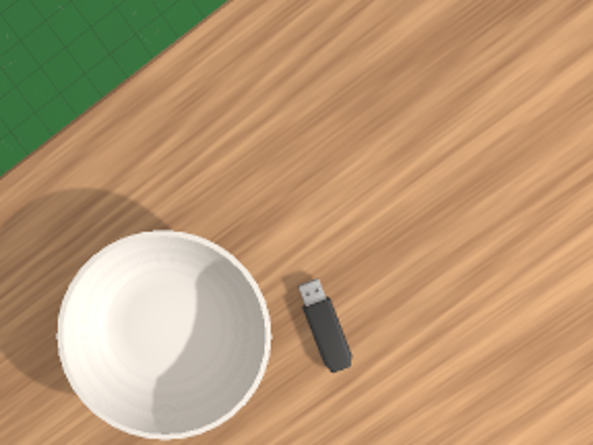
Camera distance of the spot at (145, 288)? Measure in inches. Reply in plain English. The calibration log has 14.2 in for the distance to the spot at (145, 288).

The spot at (145, 288) sits 14.2 in from the camera.

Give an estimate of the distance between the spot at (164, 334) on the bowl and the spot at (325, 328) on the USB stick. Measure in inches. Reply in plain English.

The distance from the spot at (164, 334) on the bowl to the spot at (325, 328) on the USB stick is 3 in.

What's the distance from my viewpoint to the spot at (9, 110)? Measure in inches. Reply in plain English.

The range from the camera to the spot at (9, 110) is 33.8 in.

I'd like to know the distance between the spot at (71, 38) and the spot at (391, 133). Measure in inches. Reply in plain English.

The distance from the spot at (71, 38) to the spot at (391, 133) is 23.6 in.

